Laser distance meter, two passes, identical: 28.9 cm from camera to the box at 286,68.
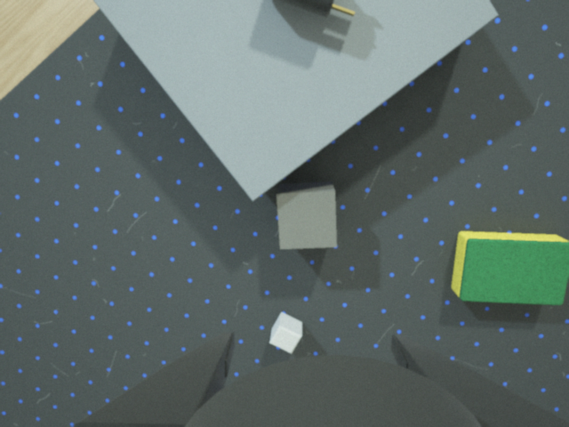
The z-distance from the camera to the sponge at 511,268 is 34.8 cm.
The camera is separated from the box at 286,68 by 28.9 cm.
